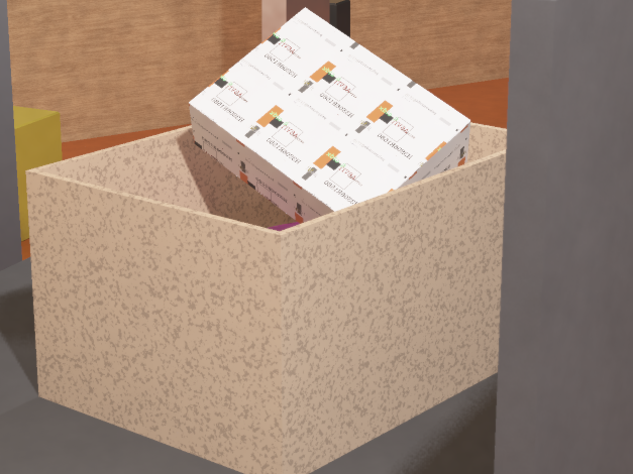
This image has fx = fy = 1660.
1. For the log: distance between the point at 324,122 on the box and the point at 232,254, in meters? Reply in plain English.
That's roughly 0.23 meters.
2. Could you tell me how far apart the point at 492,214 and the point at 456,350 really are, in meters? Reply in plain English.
I get 0.13 meters.
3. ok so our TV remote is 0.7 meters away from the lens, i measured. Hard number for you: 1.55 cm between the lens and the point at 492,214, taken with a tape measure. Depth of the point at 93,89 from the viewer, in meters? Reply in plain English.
Looks like 5.02 meters.
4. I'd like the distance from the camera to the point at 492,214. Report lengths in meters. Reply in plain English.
It looks closer to 1.55 meters, so I'd double-check that 1.55 cm.
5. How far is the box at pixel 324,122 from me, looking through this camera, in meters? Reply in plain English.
Approximately 1.52 meters.
